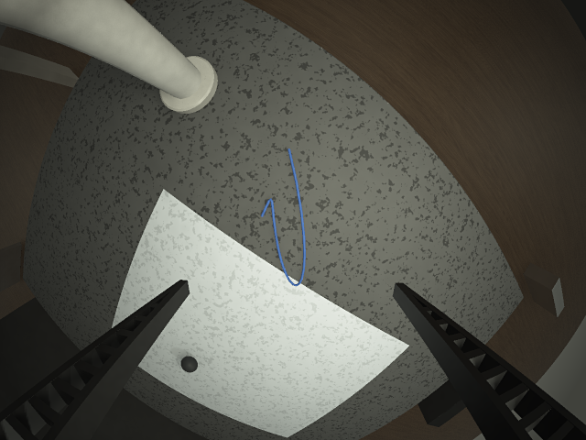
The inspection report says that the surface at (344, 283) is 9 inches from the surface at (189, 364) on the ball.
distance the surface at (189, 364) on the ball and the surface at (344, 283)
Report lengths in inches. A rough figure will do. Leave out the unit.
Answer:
9
